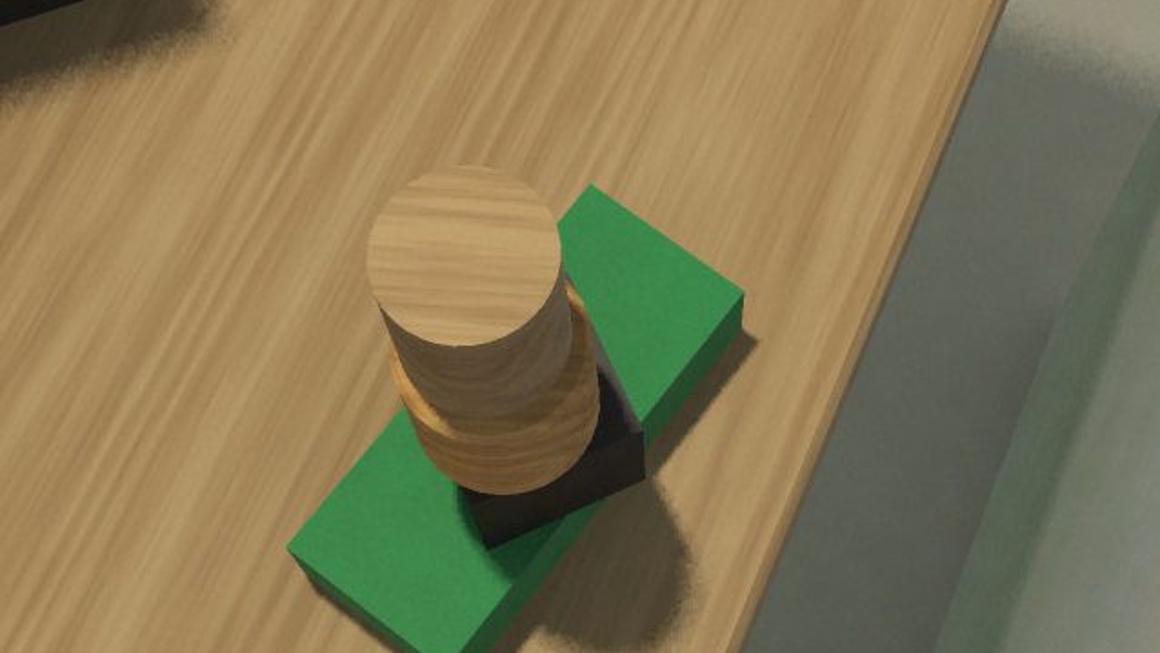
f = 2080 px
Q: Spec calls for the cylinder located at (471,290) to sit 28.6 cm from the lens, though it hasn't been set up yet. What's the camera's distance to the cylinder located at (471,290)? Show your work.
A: Real size ≈ 2.5 cm
Edge pixels: (383, 321), (563, 262)
Size in the image = sqrt((563 - 383)^2 + (321 - 262)^2) = 189 px
Distance = focal length * real size / size in the image = 2080 * 2.5 / 189 = 27.5 cm
